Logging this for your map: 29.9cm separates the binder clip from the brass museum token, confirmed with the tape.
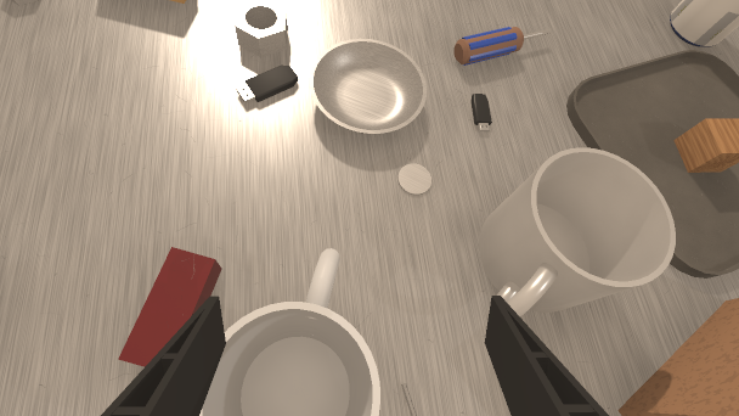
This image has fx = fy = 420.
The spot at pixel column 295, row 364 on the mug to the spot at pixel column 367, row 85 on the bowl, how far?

~21.4cm

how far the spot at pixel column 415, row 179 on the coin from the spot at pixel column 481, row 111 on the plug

~8.5cm

